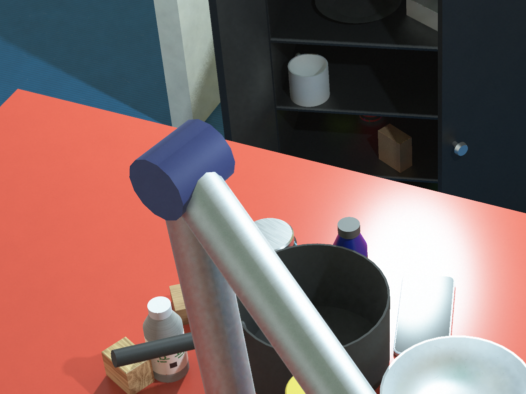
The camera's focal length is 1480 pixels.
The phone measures 0.07 metres across.
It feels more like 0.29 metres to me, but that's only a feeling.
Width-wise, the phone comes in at 0.07 metres.
